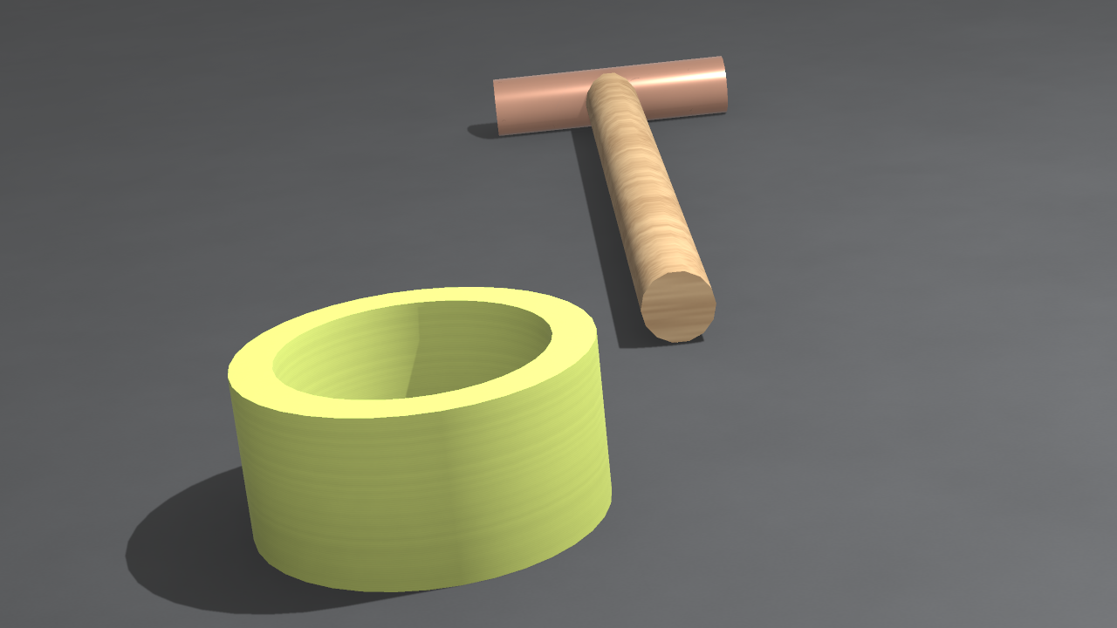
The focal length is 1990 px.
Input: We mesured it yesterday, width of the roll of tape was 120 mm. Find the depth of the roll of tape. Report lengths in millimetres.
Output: 613
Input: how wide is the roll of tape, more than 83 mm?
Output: Yes
